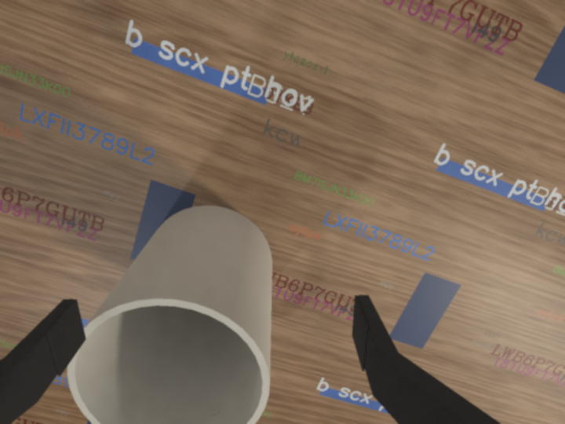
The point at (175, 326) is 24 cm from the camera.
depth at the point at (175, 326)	24 cm
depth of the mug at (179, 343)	23 cm
